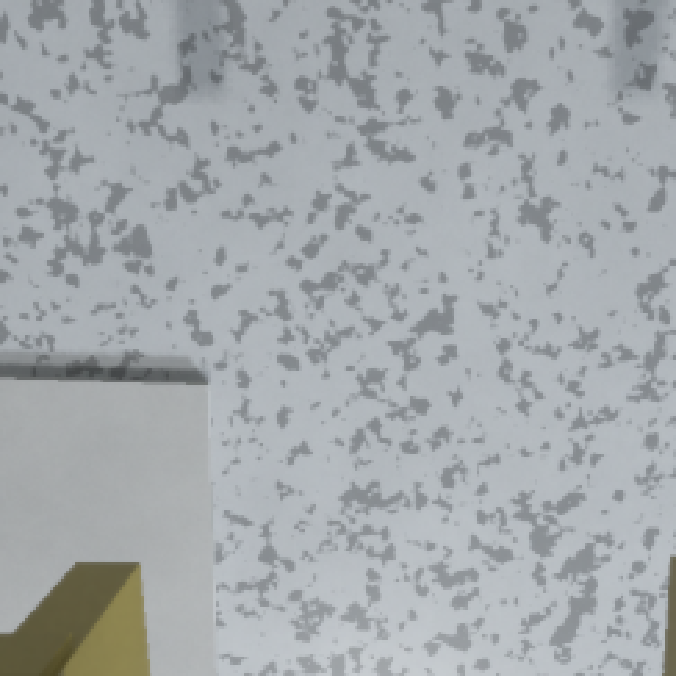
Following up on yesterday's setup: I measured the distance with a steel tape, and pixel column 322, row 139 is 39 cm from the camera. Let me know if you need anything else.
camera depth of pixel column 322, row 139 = 39 cm.
